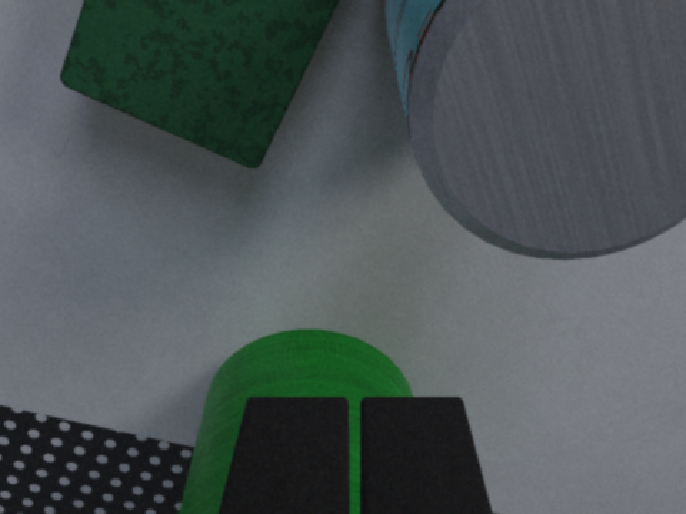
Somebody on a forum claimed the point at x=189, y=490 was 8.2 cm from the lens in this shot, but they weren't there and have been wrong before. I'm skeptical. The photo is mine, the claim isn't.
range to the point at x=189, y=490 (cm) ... 26.7
